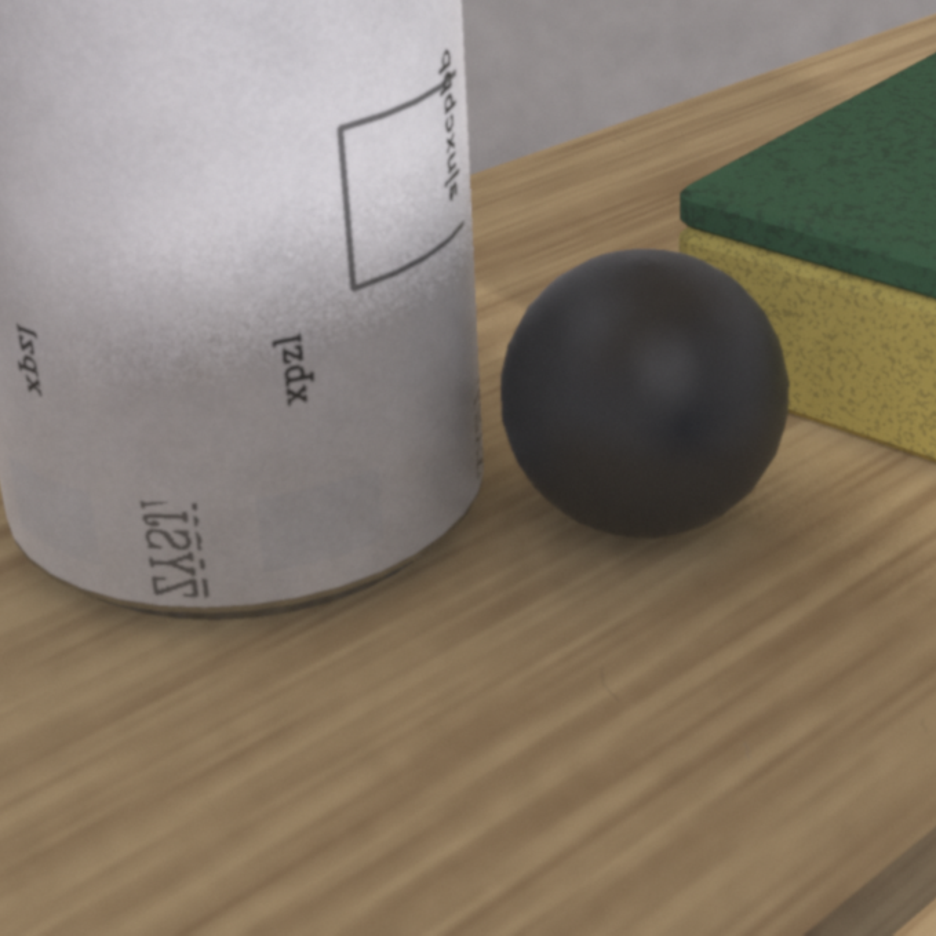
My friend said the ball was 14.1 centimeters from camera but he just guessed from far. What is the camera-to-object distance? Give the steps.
Real span ≈ 3.8 cm
Edges: (501, 393), (789, 393)
Span in pixels = 789 − 501 = 288 px
Focal length ≈ 1860 px
Depth = focal length × real span ÷ span in pixels = 1860 × 3.8 ÷ 288 = 24.5 cm
